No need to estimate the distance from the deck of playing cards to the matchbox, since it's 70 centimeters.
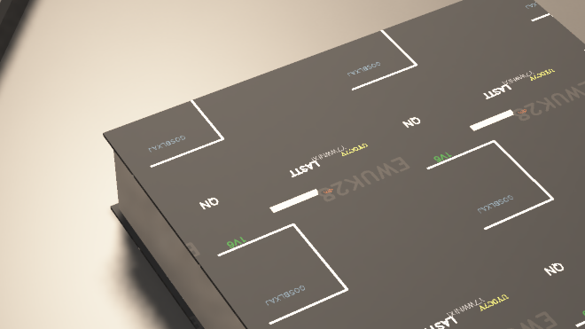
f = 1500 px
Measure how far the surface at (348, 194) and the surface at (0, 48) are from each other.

The straight-line distance between the surface at (348, 194) and the surface at (0, 48) is 12.5 centimeters.

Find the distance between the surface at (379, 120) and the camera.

Along the camera's viewing axis, the surface at (379, 120) is 36.8 centimeters out.

